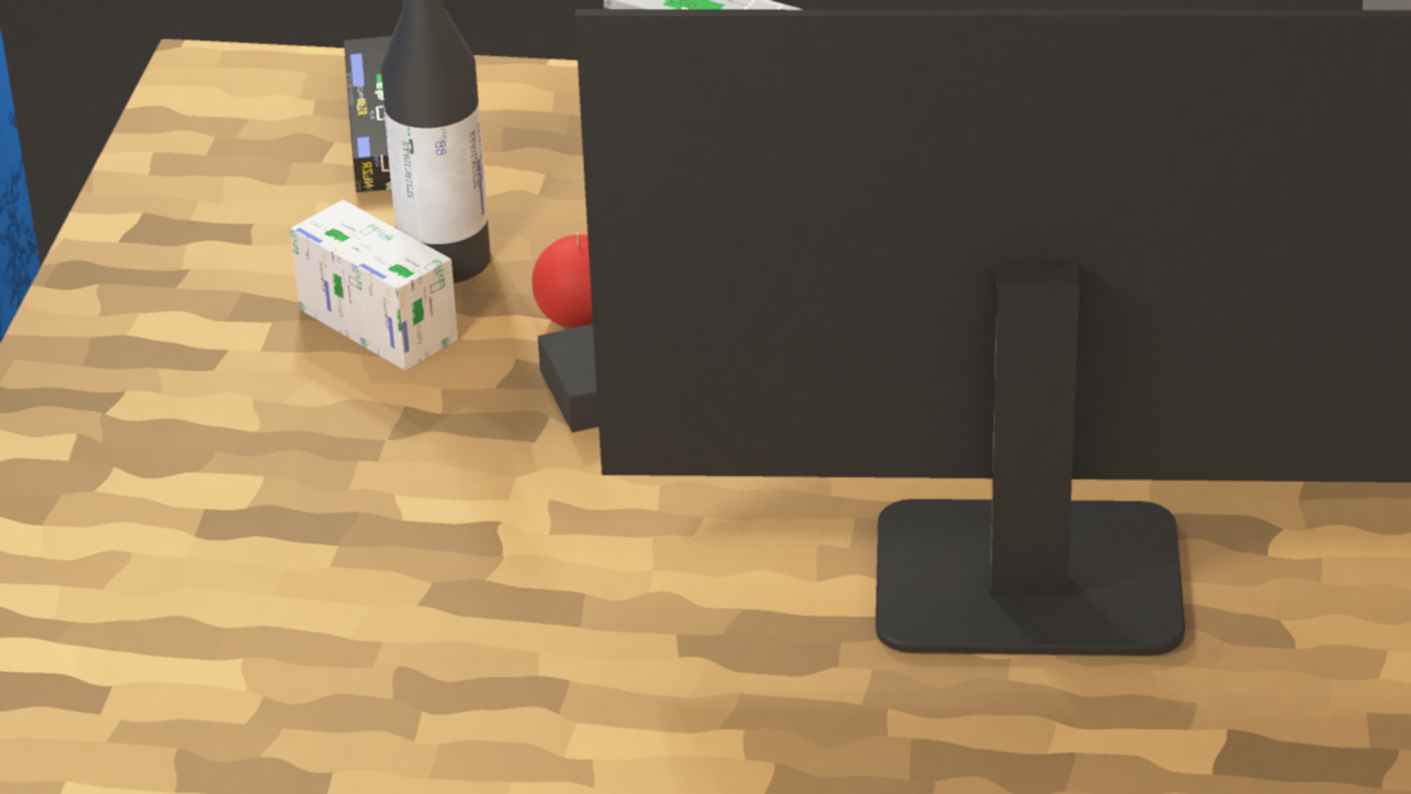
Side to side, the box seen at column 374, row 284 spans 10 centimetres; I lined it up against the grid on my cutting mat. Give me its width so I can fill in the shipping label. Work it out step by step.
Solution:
Real size: about 10.0 cm (your figure)
So the width is 10.0 cm.
